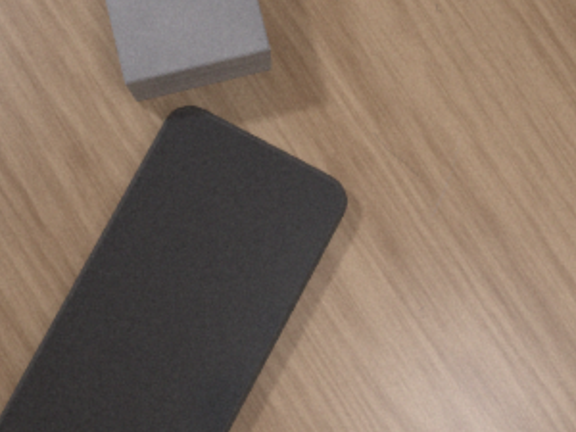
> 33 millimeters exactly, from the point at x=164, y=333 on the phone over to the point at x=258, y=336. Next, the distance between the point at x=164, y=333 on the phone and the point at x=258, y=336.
33 millimeters
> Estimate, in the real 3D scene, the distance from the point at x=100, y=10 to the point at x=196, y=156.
69 millimeters
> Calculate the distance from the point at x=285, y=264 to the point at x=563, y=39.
134 millimeters
